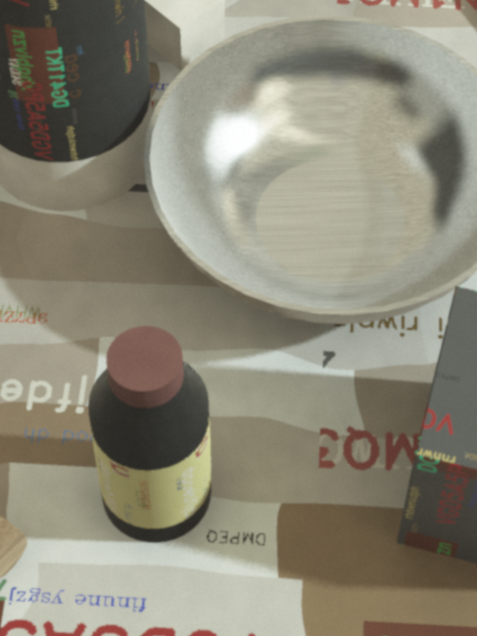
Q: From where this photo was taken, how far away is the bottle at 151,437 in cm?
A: About 61 cm
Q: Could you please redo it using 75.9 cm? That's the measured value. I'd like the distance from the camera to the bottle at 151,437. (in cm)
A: 75.9 cm
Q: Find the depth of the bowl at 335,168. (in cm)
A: About 98.8 cm
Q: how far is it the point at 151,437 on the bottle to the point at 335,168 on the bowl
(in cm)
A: About 29.7 cm
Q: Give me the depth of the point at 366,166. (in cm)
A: About 98.8 cm
